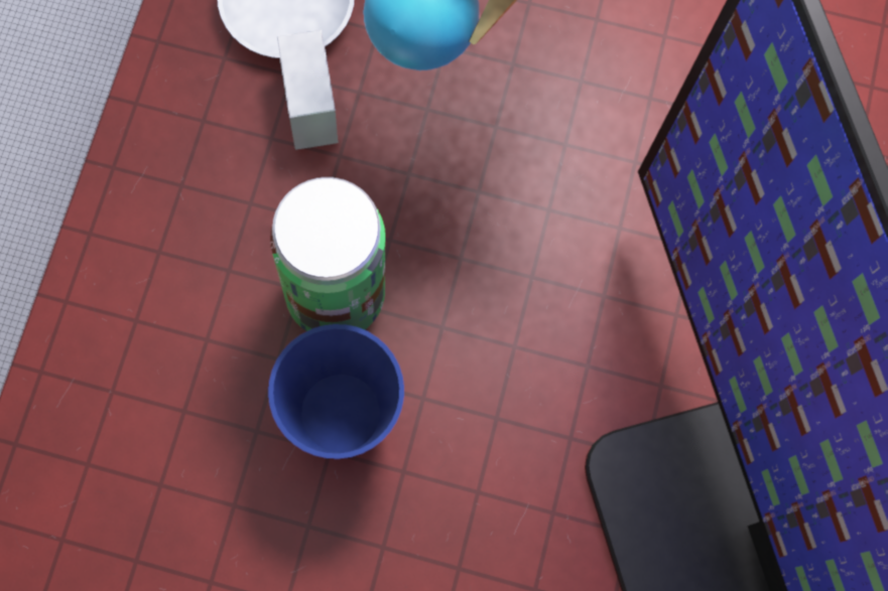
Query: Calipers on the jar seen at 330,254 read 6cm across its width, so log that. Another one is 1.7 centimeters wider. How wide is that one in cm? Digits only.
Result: 7.7
